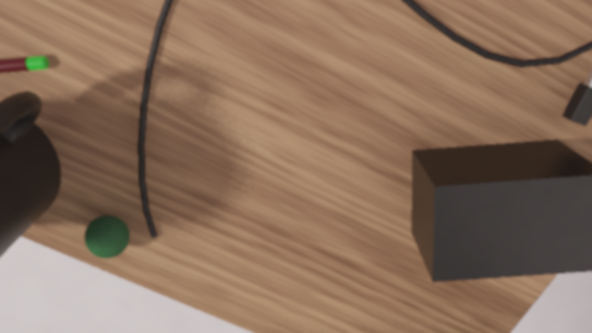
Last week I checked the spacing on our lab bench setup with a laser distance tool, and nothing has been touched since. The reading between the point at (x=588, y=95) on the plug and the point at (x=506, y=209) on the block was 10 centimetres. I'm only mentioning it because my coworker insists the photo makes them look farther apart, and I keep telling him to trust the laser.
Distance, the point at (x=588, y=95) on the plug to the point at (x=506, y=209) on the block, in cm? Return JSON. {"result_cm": 10}
